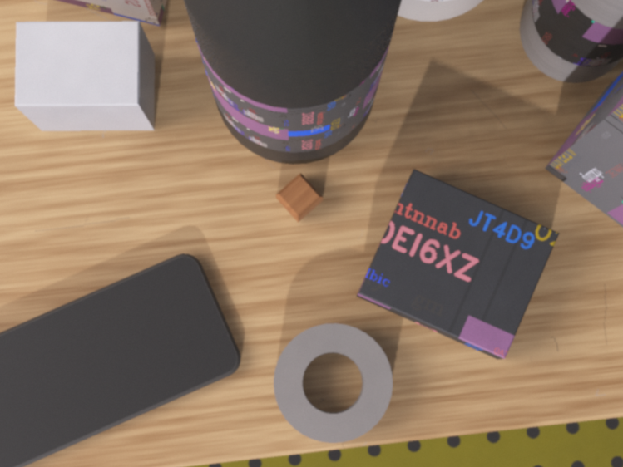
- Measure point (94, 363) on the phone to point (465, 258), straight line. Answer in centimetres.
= 20.2
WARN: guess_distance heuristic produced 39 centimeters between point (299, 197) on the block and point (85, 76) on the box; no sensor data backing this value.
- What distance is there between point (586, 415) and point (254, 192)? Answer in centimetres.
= 21.4
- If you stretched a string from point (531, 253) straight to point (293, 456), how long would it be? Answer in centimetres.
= 89.7
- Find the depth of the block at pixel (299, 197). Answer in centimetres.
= 70.4
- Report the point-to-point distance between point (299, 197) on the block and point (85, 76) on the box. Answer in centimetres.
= 12.9
